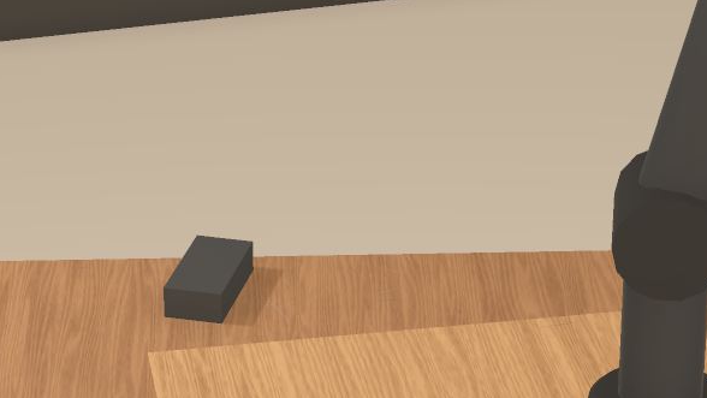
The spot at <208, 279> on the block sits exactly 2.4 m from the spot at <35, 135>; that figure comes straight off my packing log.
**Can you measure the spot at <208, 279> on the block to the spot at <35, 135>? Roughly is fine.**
2.4 m

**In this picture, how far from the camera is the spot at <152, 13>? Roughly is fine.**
about 4.6 m

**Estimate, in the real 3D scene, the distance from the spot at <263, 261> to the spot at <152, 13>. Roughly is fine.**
about 2.7 m

